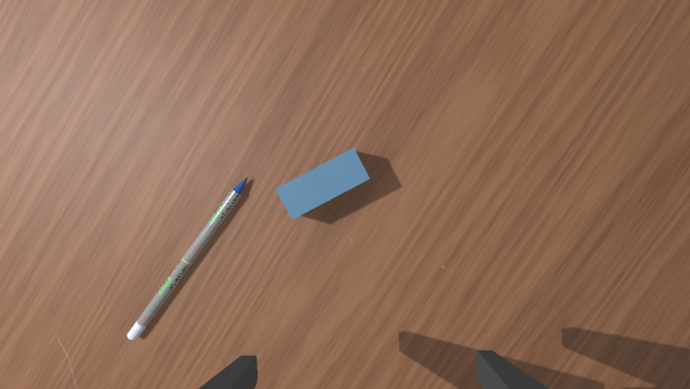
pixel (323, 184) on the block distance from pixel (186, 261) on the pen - 0.106m
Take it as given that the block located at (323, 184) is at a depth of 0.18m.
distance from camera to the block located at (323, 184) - 0.18m
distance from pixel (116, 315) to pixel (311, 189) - 0.151m
